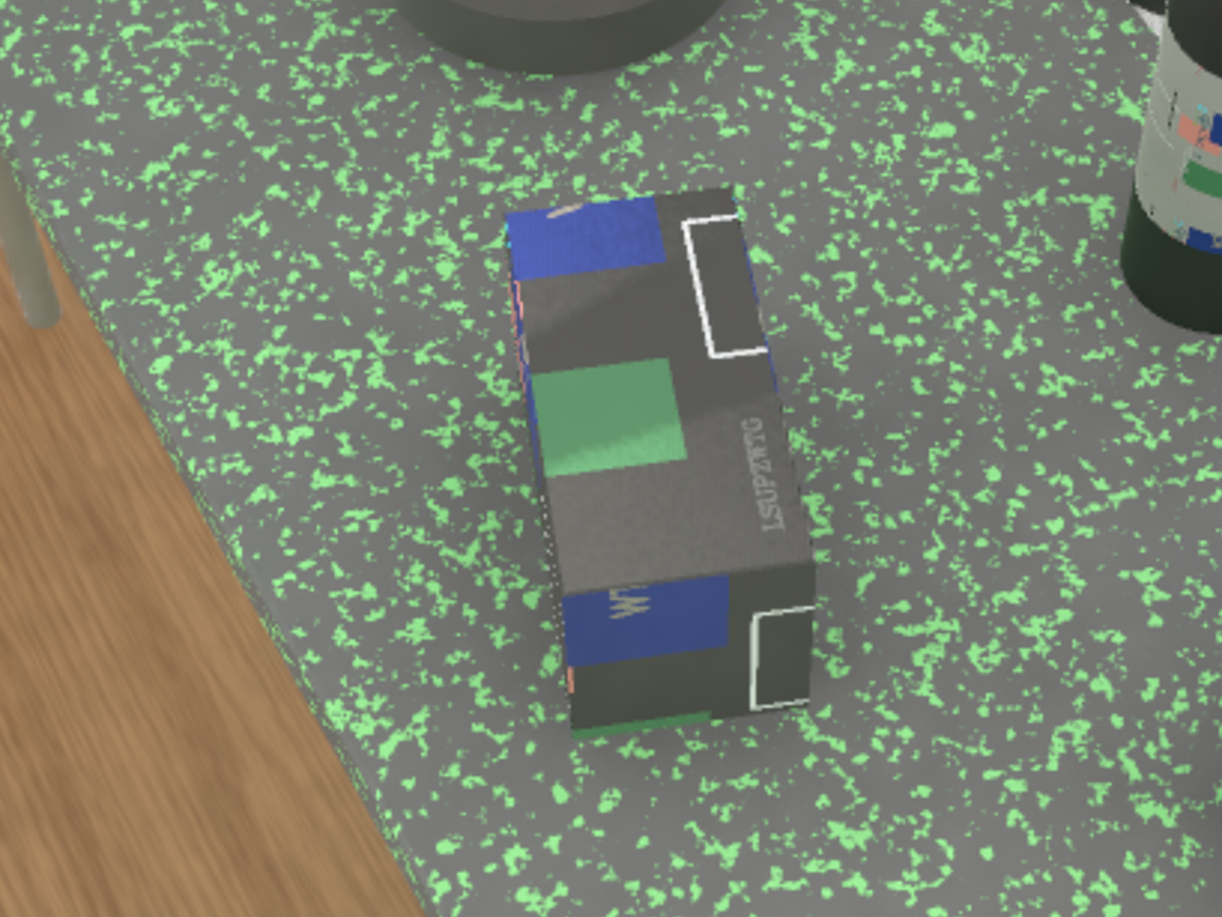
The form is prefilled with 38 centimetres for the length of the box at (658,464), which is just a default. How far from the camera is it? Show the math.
Real span: about 15.6 cm
Edges: (626, 201), (705, 721)
Apparent span = sqrt((705 - 626)^2 + (721 - 201)^2) = 526 px
Focal length: about 2680 px
Depth = focal length * real span / apparent span = 2680 * 15.6 / 526 = 79.5 cm
